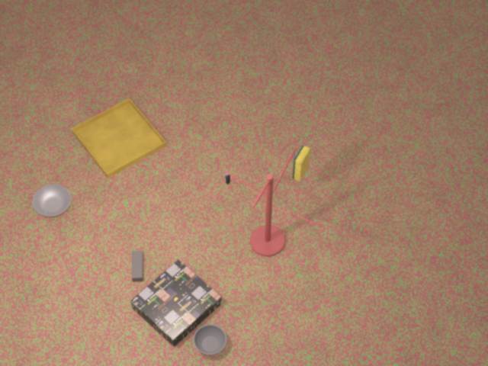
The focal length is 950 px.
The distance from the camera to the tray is 3.17 meters.
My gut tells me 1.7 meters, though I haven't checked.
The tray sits 3.17 meters from the camera.
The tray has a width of 0.23 meters.
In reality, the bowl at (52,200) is 0.12 meters wide.
